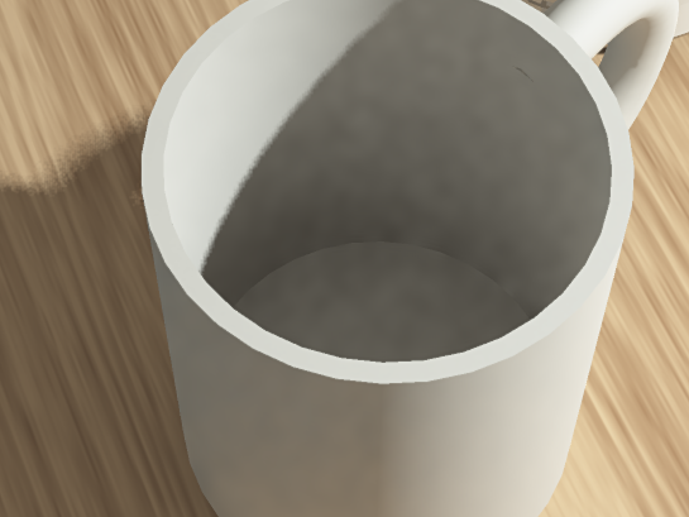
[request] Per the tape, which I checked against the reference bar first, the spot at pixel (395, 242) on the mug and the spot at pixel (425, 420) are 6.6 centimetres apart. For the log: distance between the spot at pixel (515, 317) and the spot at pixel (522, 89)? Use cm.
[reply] 4.4 cm
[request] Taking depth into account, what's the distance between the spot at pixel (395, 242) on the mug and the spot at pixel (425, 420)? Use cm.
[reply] 6.6 cm
